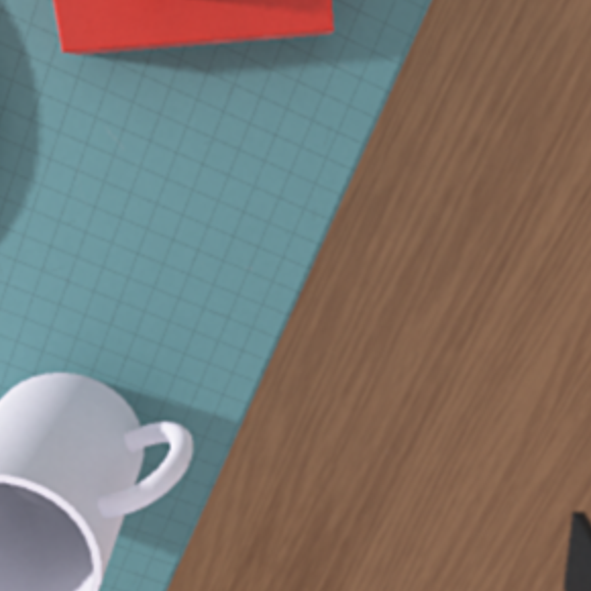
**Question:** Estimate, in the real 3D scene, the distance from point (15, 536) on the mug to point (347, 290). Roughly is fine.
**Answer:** 94 cm

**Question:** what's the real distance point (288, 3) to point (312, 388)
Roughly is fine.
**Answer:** 104 cm

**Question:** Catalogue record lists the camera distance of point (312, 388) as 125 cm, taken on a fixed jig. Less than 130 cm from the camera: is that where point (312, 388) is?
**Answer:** yep

